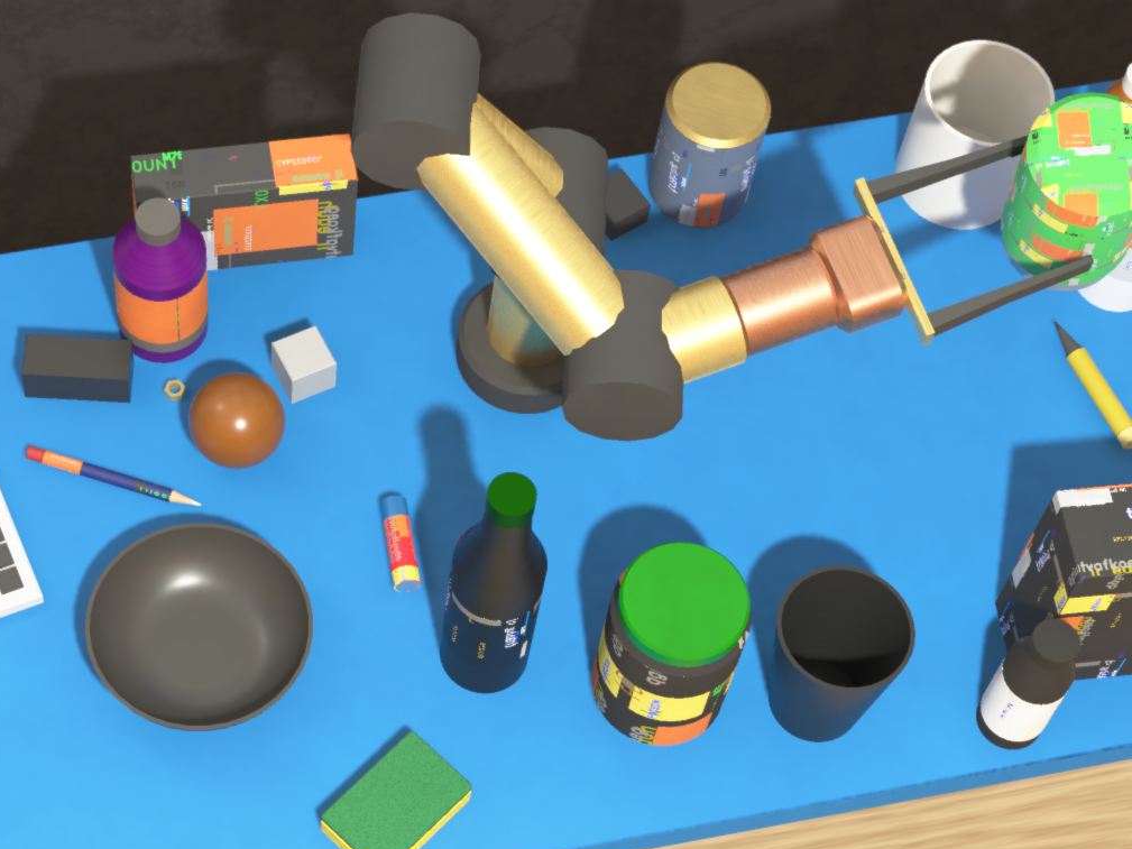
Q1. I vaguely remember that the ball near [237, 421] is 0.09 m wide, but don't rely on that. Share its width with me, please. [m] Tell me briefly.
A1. Close to 0.06 meters.

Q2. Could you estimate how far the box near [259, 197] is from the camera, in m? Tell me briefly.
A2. I'd estimate 1.96 meters.

